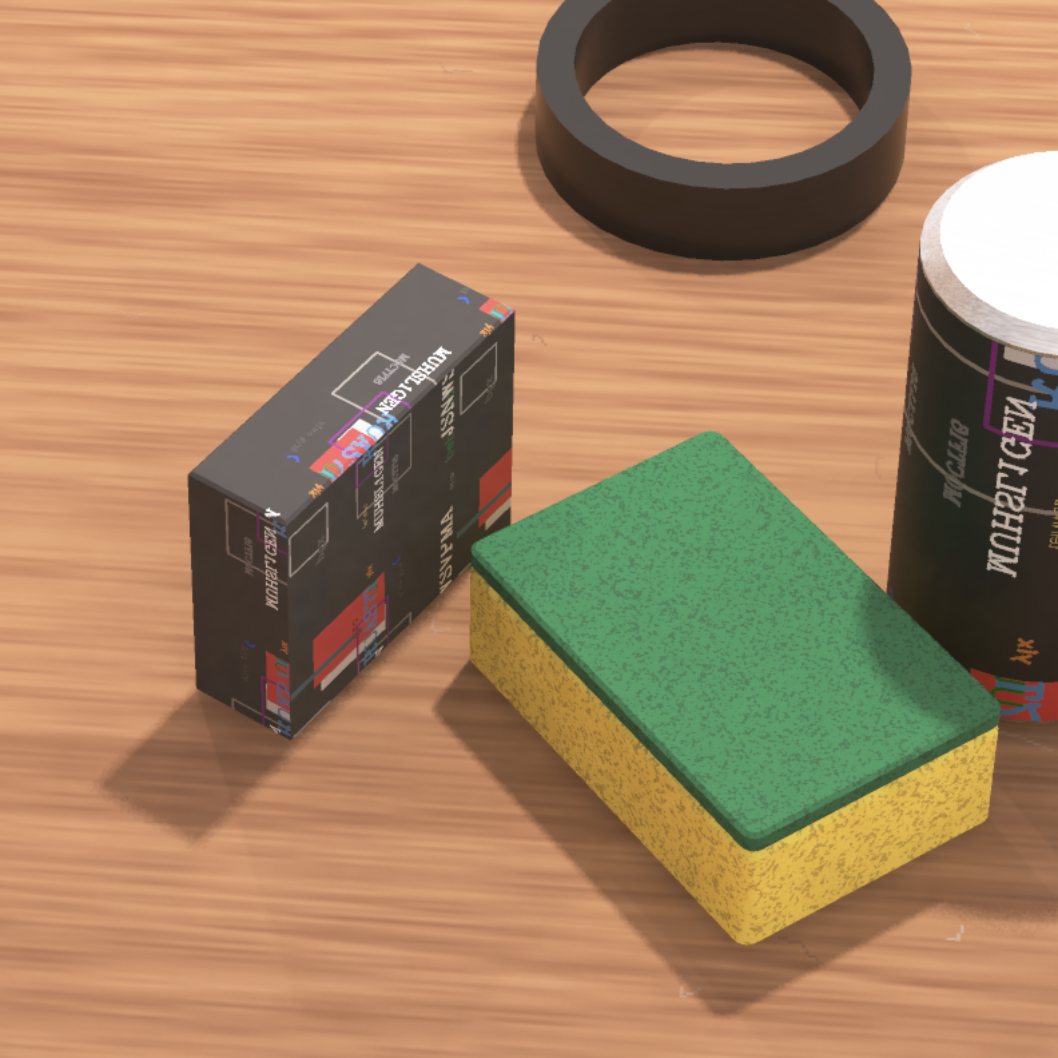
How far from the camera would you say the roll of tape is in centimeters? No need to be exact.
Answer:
127 centimetres.
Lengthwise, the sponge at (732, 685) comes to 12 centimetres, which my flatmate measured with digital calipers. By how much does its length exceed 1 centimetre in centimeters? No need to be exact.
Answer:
11 centimetres.
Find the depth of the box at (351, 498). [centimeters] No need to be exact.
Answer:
120 centimetres.
